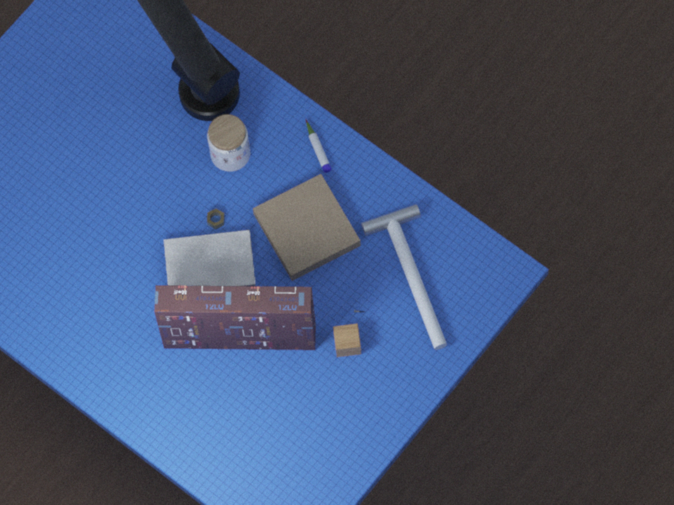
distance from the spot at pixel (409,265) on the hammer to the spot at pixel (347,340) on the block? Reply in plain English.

The distance is about 0.6ft.

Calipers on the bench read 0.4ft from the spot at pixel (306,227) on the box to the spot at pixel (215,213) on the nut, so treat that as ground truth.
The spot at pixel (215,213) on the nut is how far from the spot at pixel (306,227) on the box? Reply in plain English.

According to the information above, 0.4ft.

